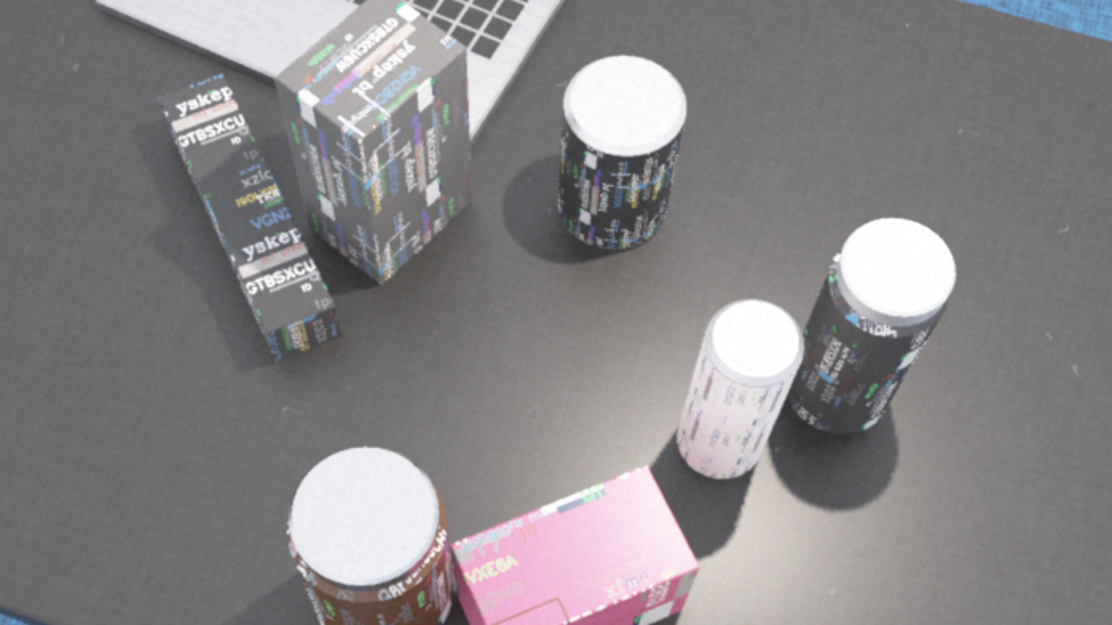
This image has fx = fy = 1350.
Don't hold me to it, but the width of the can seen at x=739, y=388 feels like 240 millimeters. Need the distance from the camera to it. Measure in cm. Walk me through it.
Actual span ≈ 4.9 cm
Edges: (695, 375), (781, 404)
Span in the image = √((781 - 695)² + (404 - 375)²) = 91 px
Distance from the camera = focal length × actual span / span in the image = 1350 × 4.9 / 91 = 72.7 cm
